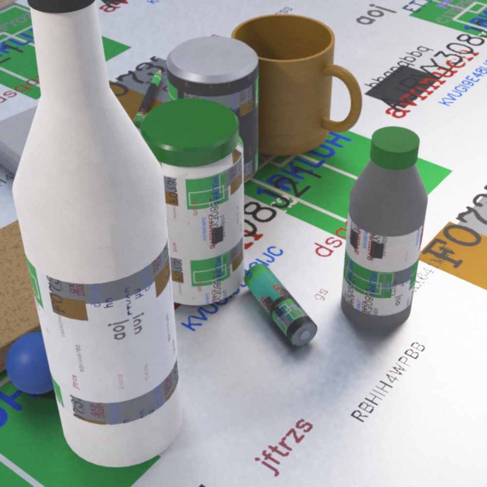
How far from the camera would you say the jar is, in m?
0.583 meters
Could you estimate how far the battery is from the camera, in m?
0.624 meters
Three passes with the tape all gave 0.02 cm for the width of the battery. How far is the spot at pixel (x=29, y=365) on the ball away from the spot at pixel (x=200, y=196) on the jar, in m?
0.152 meters
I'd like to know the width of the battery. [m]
It looks closer to 0.02 meters, so I'd double-check that 0.02 cm.
